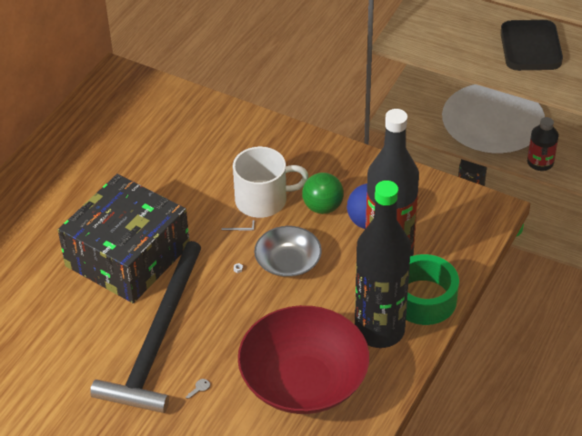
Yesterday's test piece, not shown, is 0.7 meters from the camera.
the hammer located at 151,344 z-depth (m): 2.05
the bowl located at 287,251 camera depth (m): 2.2
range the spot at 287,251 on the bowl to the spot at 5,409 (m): 0.5
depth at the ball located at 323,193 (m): 2.21
